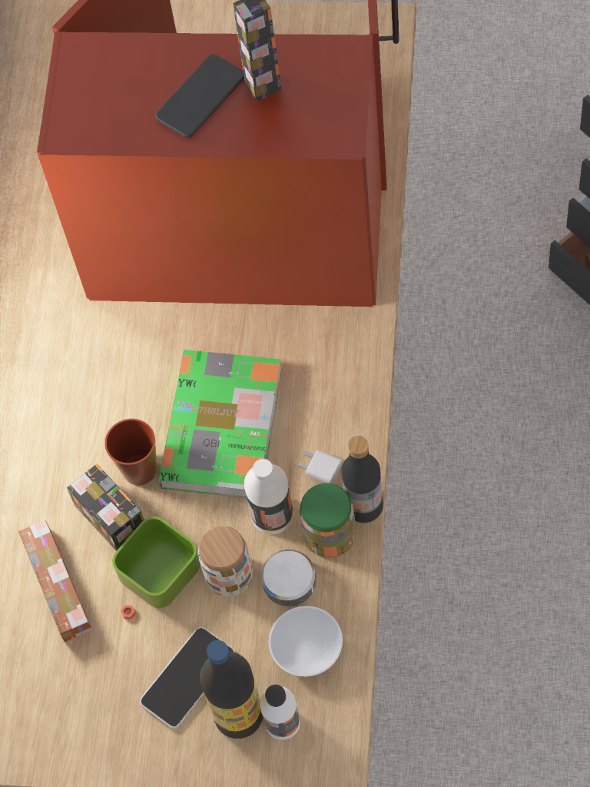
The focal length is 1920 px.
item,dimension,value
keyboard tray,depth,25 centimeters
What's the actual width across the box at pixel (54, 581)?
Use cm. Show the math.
Distance from the camera: about 301.9 cm
Edge pixels: (41, 586), (68, 575)
Size in the image = sqrt((68 - 41)^2 + (586 - 575)^2) = 29 px
Real size = distance from the camera * size in the image / focal length = 301.9 * 29 / 1920 = 4.6 cm
